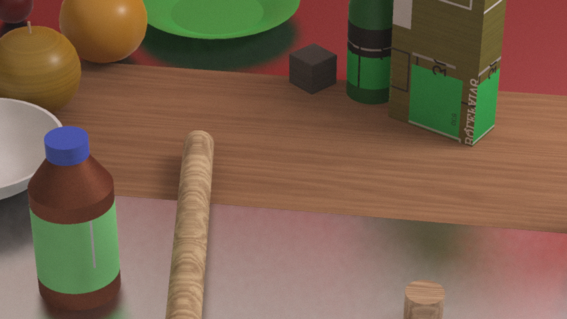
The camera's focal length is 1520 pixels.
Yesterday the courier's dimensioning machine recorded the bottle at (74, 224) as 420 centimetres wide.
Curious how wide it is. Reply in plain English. Roughly 5.8 centimetres. The 420 centimetres figure must have the wrong number or unit.
